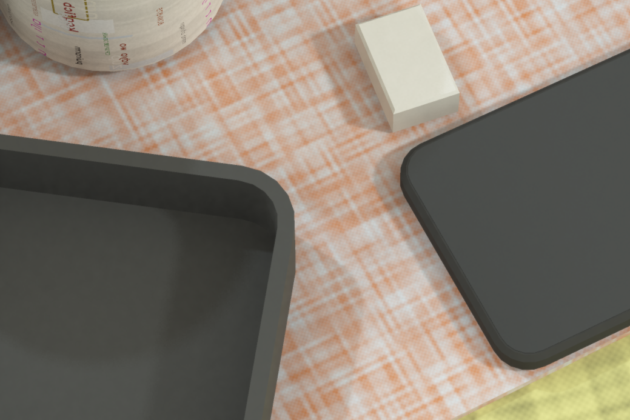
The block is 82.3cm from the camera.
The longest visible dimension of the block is 3.2cm.
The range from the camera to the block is 82.3cm.
